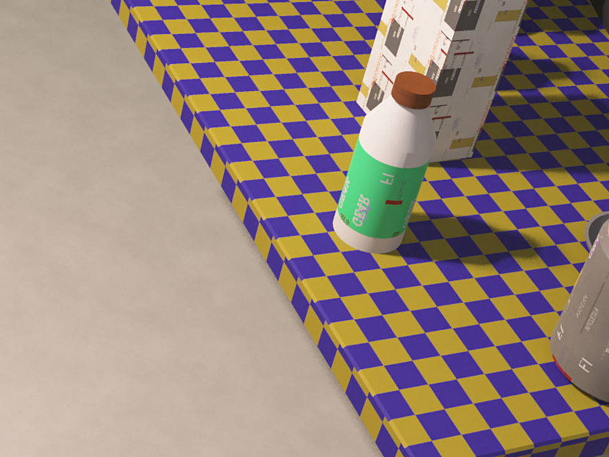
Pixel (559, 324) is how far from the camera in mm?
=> About 976 millimetres
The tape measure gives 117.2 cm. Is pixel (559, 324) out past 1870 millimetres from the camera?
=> Nope
